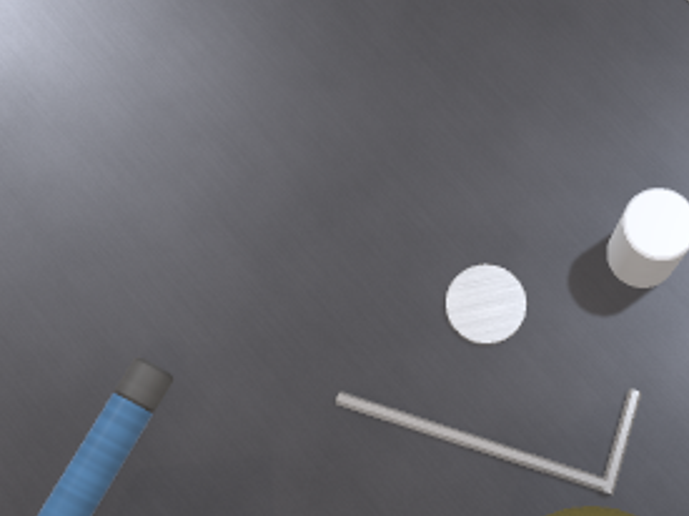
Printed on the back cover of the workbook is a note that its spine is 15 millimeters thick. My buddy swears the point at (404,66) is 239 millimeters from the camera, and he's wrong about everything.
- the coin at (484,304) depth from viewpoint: 325 millimeters.
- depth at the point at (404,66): 348 millimeters.
